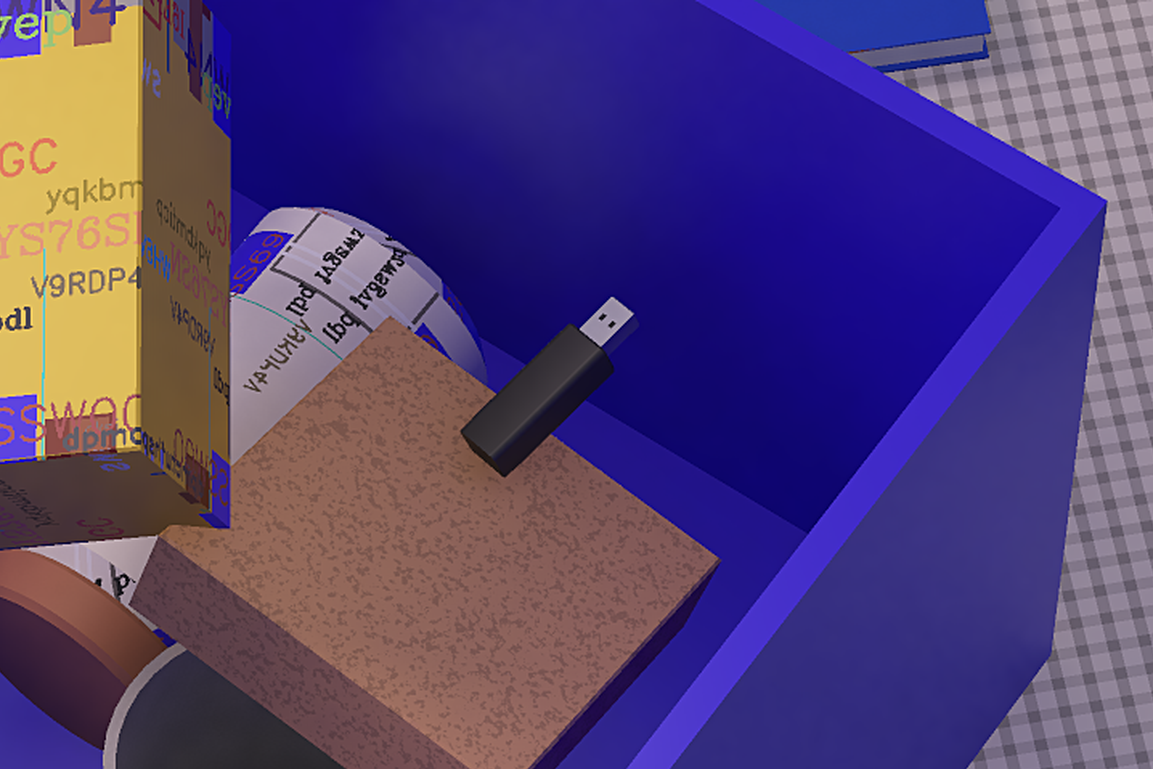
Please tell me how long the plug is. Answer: 0.052 m
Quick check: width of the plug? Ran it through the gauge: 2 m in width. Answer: I think there's been a mix-up: it looks like 0.016 m, not 2 m.
